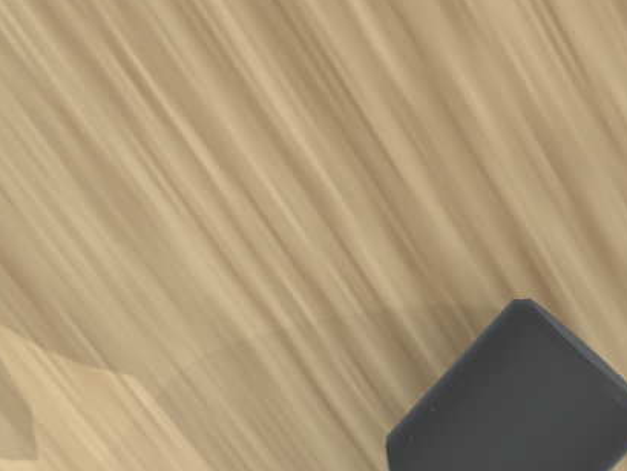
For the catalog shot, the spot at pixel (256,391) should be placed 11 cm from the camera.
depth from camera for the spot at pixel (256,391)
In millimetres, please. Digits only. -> 113
